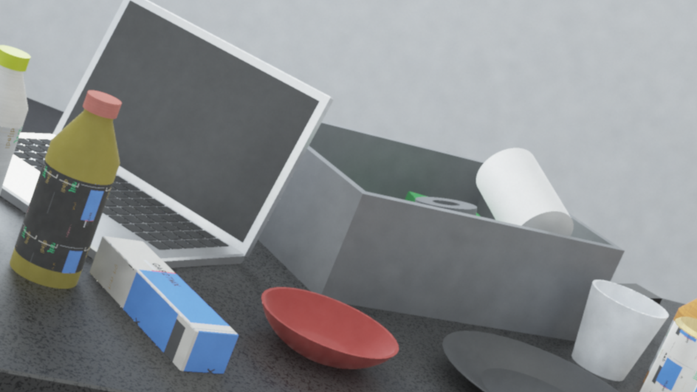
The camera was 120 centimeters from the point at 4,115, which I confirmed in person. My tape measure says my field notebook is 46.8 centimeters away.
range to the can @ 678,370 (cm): 139
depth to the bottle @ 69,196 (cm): 112.6
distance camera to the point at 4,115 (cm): 120
